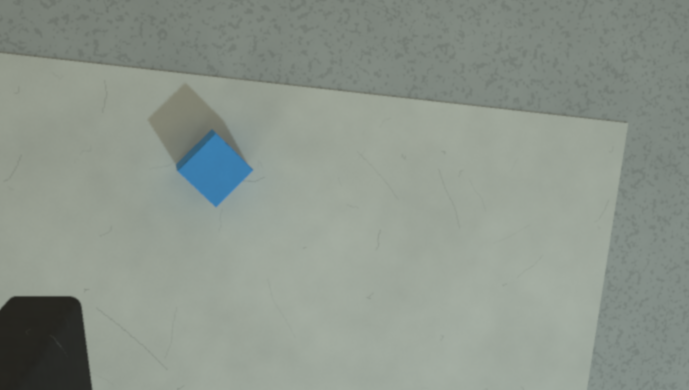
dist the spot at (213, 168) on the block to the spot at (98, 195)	6 cm
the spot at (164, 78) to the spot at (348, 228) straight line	12 cm
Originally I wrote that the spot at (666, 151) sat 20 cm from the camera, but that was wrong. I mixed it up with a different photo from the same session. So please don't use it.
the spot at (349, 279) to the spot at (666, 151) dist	20 cm
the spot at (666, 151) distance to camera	43 cm
